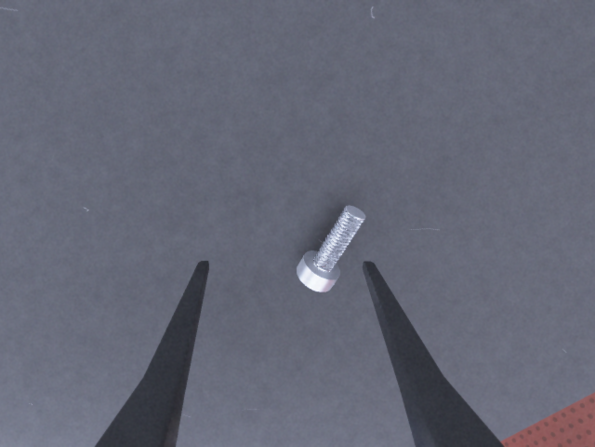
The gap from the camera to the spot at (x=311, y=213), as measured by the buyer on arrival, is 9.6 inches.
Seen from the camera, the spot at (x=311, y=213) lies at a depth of 9.6 inches.
